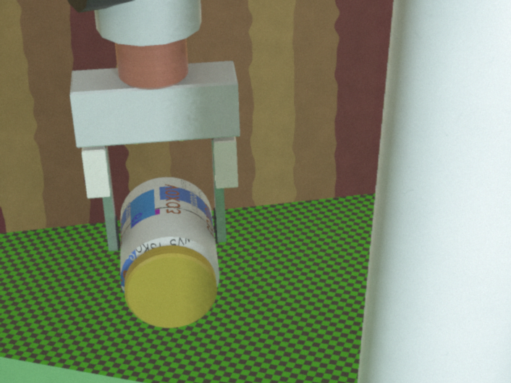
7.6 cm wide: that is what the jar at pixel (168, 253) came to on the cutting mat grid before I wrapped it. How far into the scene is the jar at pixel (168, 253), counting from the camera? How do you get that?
Actual size = 7.6 cm, as given
Edges: (120, 252), (216, 252)
Size in the image = 216 - 120 = 96 px
Focal length ~ 1100 px
Depth = focal length * actual size / size in the image = 1100 * 7.6 / 96 = 87.1 cm
